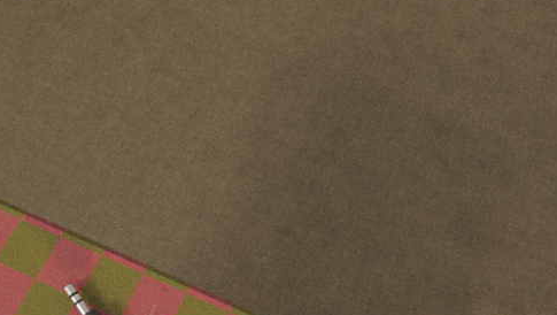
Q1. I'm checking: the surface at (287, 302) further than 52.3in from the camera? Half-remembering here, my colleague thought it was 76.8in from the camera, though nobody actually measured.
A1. no

